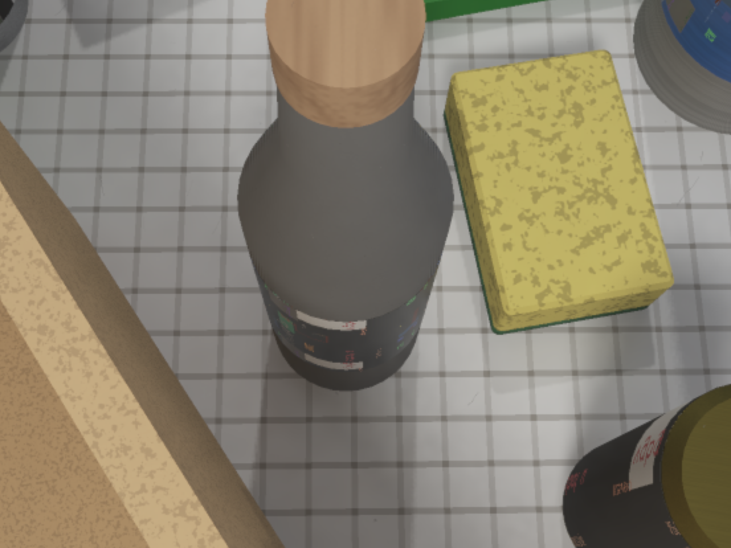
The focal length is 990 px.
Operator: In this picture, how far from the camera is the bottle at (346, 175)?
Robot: The bottle at (346, 175) sits 0.22 metres from the camera.
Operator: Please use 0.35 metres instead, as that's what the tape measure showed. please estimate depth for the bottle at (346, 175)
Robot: The bottle at (346, 175) is at a depth of 0.35 metres.
